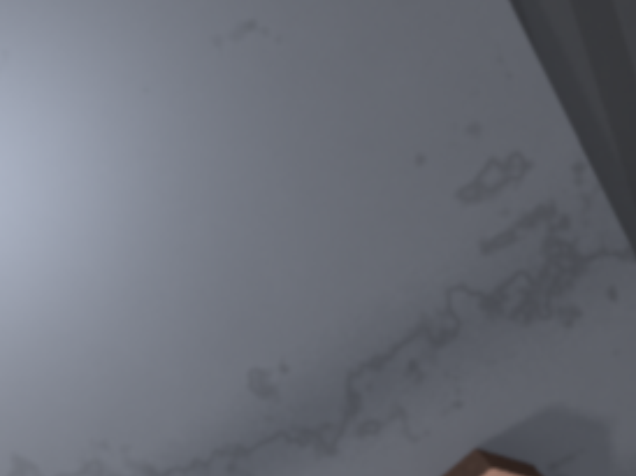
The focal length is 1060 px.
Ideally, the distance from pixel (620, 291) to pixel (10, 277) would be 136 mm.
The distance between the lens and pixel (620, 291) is 156 mm.
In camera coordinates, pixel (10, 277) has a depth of 143 mm.
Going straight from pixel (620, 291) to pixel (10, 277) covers 87 mm.
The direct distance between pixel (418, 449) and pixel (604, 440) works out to 28 mm.
